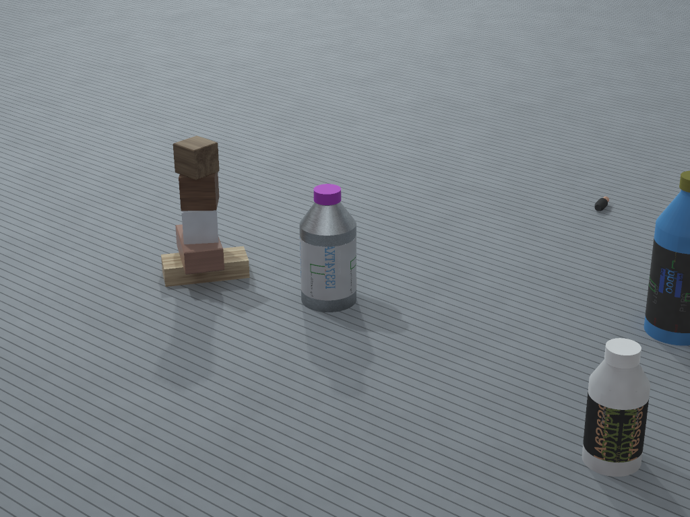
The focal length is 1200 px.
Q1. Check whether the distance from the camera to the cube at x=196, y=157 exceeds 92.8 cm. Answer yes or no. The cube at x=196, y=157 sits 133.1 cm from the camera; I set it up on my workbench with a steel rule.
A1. yes

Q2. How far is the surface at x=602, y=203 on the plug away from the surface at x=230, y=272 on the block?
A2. ~51.1 cm

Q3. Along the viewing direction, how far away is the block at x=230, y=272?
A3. ~140.5 cm

